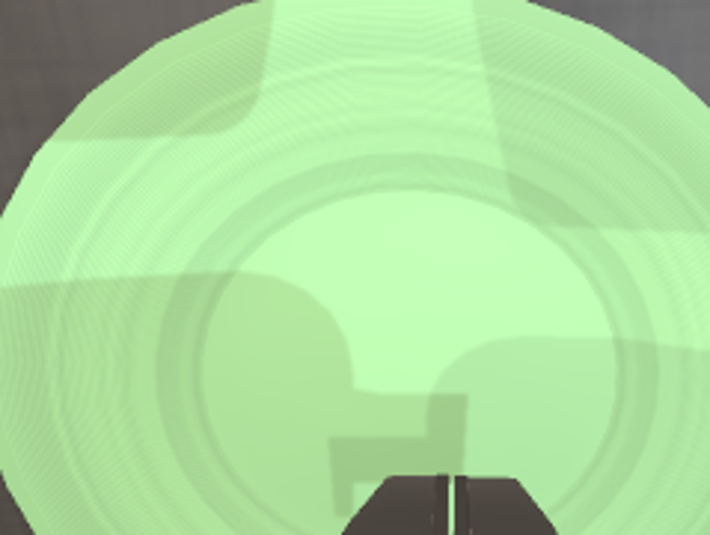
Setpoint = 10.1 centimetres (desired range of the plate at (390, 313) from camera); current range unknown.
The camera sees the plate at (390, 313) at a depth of 12.4 centimetres.
